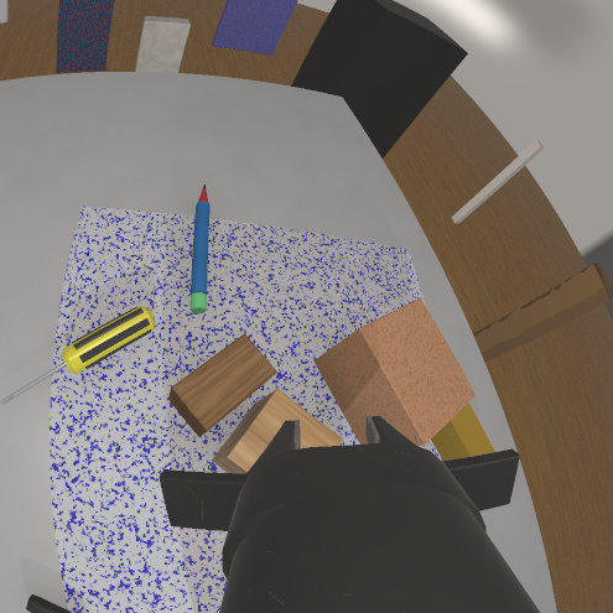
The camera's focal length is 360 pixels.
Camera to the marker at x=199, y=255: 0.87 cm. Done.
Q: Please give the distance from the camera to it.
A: Roughly 25.6 cm. The 0.87 cm figure must have the wrong number or unit.
